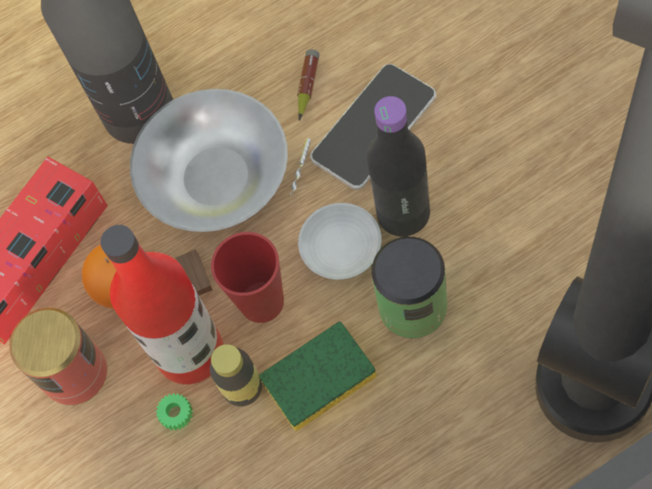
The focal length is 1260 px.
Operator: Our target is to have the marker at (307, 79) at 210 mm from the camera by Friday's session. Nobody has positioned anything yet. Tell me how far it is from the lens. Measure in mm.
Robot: 1474 mm
